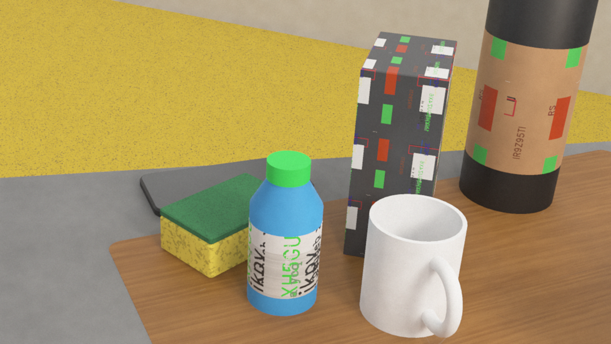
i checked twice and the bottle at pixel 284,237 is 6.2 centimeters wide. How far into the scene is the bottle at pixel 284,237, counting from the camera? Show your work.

True size = 6.2 cm (given)
Endpoints: (249, 231), (321, 235)
Size in pixels = sqrt((321 - 249)^2 + (235 - 231)^2) = 72 px
Focal length ≈ 790 px
Depth = focal length * true size / size in pixels = 790 * 6.2 / 72 = 68.0 cm
